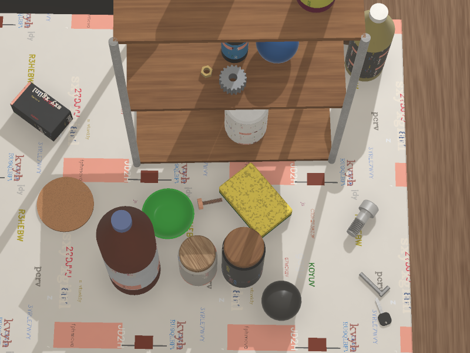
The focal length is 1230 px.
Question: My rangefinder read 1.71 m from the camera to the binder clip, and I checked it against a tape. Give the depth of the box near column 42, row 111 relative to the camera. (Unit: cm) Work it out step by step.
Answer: True span ≈ 9.9 cm
Opposite edges: (18, 94), (65, 128)
Apparent span = √((65 - 18)² + (128 - 94)²) = 58 px
Depth = focal length · true span / apparent span = 1230 · 9.9 / 58 = 209.9 cm
